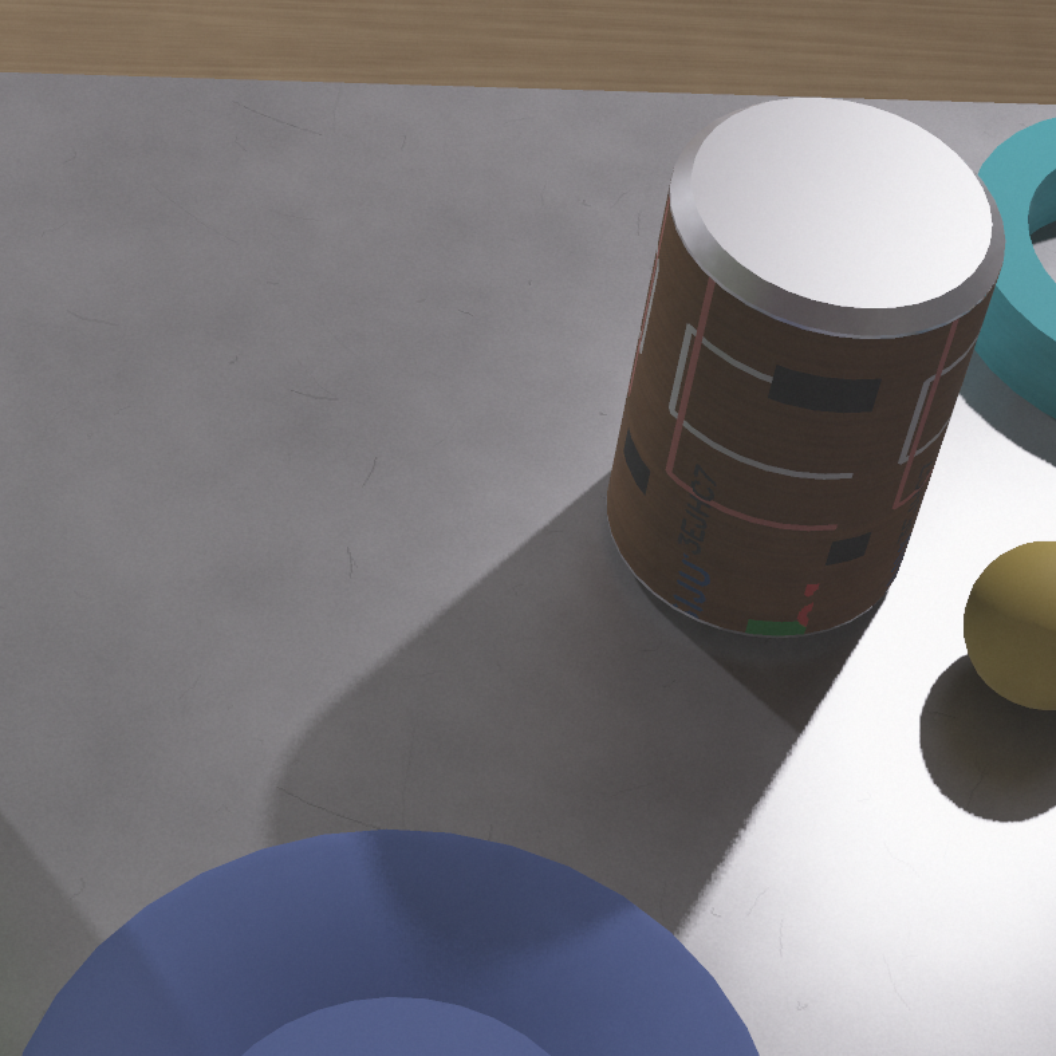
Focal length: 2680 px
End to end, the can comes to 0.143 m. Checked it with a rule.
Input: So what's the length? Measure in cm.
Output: 14.3 centimetres
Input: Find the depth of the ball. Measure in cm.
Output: 69.1 centimetres
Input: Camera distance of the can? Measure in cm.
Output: 63.7 centimetres
